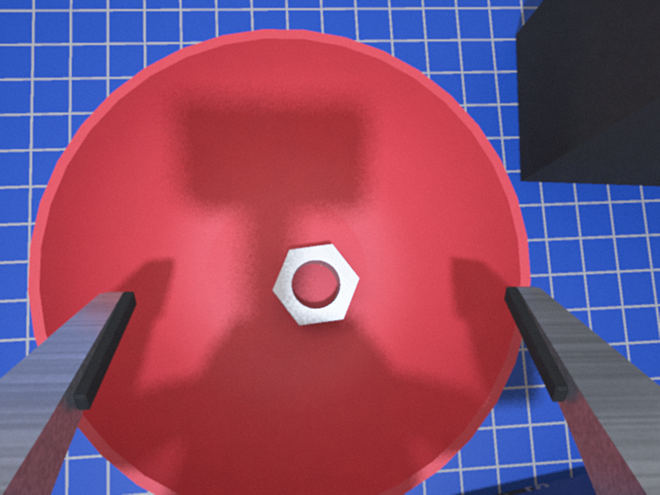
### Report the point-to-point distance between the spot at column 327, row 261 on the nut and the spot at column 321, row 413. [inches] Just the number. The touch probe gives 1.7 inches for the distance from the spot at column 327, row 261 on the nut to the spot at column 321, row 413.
1.7

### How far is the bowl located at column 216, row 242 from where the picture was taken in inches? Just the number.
6.7

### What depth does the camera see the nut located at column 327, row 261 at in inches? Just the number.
6.3

